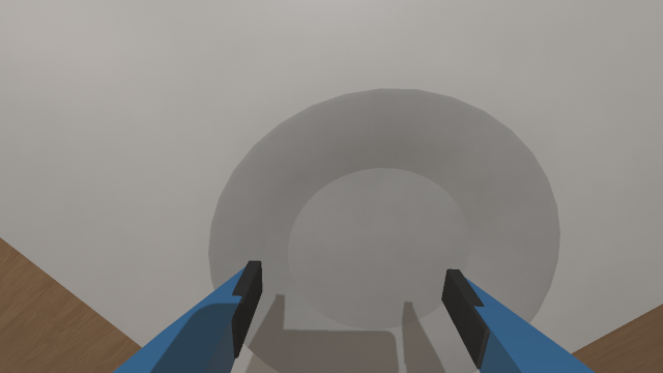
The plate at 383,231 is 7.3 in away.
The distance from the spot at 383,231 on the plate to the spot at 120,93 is 6.8 in.
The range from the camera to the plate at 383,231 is 7.3 in.
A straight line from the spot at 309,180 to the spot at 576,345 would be 9.2 in long.
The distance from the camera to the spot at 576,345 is 8.6 in.
